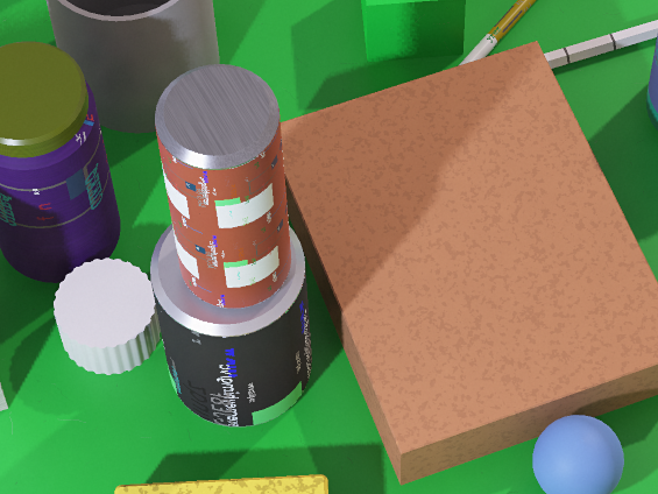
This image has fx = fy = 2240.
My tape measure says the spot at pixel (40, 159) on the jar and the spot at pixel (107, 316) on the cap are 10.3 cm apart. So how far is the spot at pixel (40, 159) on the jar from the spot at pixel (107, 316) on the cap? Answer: 10.3 cm.
